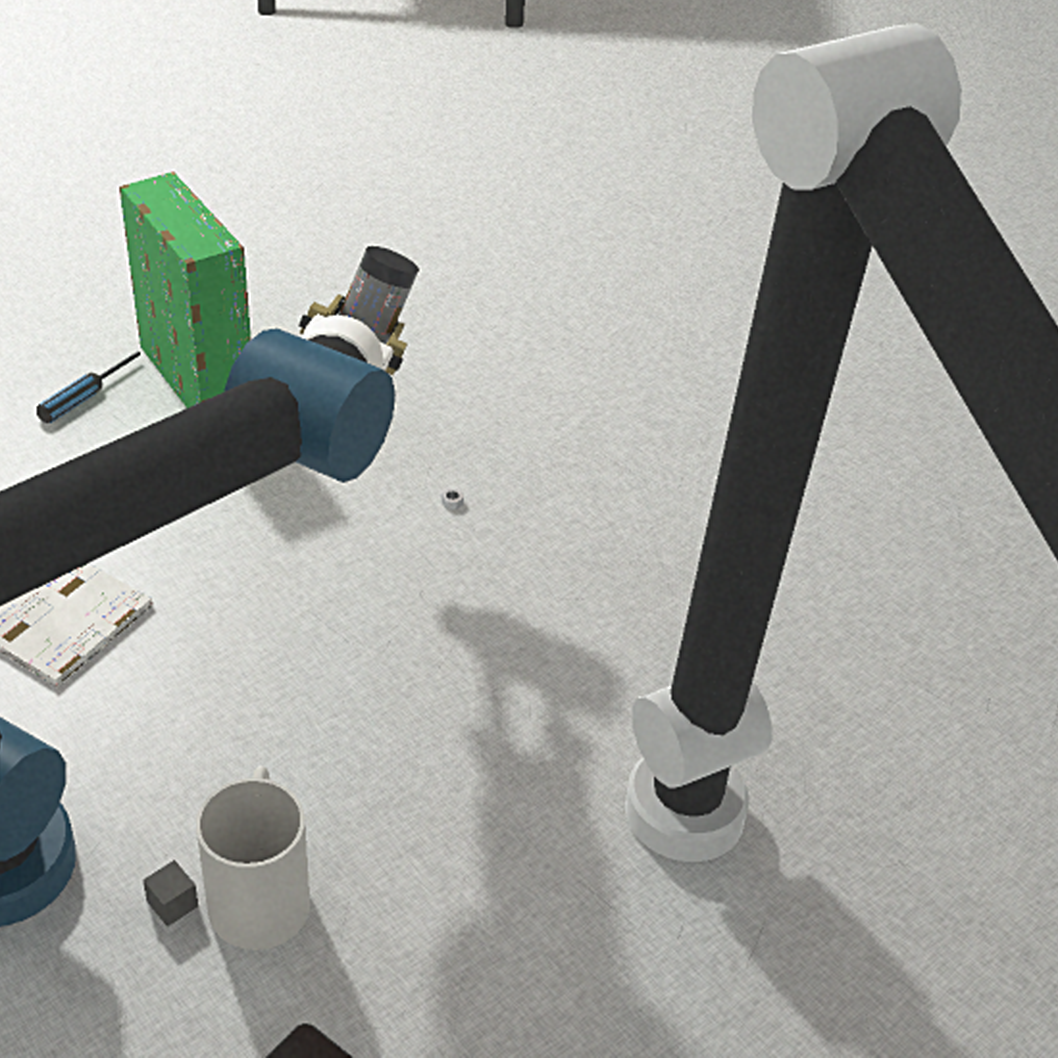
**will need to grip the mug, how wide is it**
Roughly 7.4 cm.

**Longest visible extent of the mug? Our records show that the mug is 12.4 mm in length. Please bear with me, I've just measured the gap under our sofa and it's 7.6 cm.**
That 12.4 mm doesn't fit this picture. I'd estimate 12.4 cm.

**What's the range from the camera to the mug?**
It's roughly 119.2 cm from the lens.

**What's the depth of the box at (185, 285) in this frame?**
It's 151.7 cm away.

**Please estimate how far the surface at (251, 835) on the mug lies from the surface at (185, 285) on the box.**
I get 57 cm.

